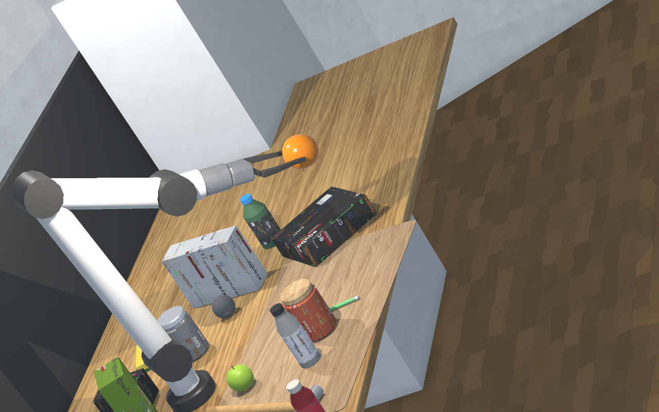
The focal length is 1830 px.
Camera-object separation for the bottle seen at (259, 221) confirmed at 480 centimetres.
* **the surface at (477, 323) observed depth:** 595 centimetres
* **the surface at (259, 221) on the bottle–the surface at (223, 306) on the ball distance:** 30 centimetres
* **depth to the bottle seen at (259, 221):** 480 centimetres
